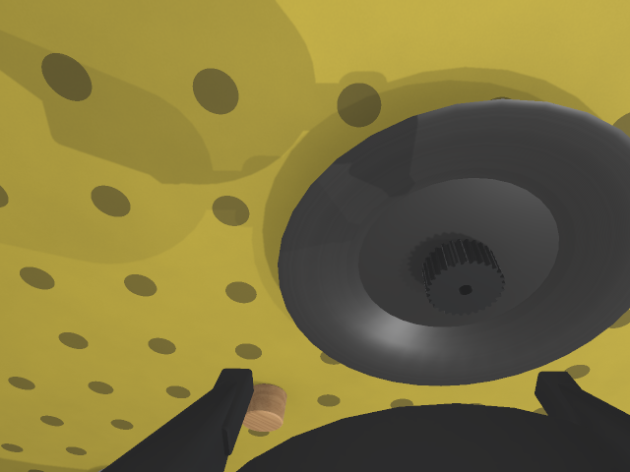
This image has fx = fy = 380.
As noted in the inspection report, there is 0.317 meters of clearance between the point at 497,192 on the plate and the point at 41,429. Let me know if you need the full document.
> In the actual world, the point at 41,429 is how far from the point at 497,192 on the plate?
0.317 meters
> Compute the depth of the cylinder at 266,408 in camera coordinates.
approximately 0.206 meters
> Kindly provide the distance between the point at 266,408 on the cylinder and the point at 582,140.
approximately 0.19 meters
